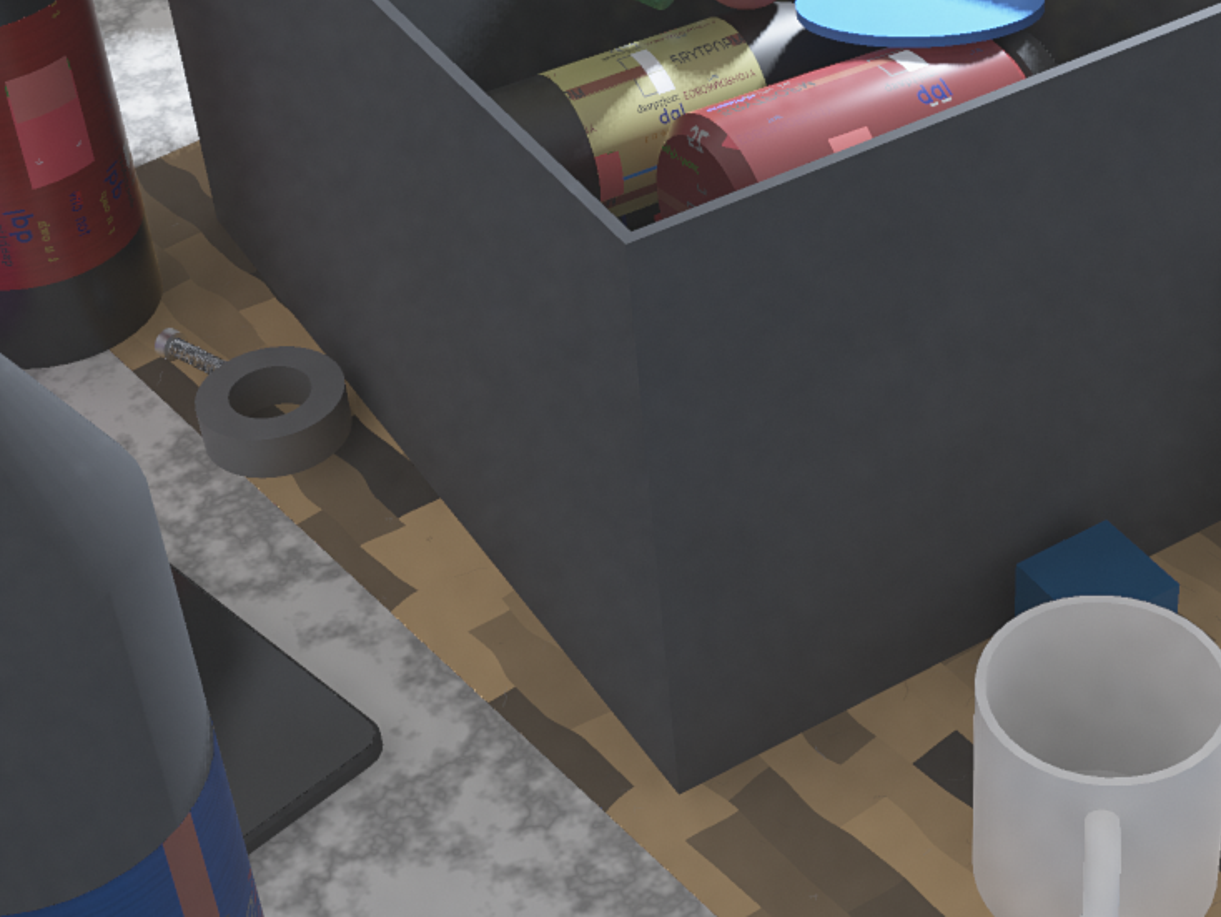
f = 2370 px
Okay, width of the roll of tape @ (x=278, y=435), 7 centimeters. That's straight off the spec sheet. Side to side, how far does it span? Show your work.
Actual span ≈ 7.0 cm (as stated)
There's nothing to calculate: the width is 7.0 cm.
